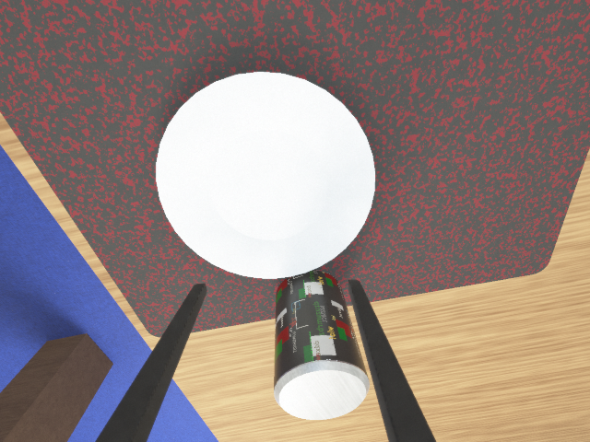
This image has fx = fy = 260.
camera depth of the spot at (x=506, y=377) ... 393 millimetres
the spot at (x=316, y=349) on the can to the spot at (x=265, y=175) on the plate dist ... 143 millimetres
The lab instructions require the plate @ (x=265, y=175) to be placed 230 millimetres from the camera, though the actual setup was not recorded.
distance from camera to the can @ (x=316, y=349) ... 191 millimetres
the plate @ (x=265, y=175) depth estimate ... 223 millimetres
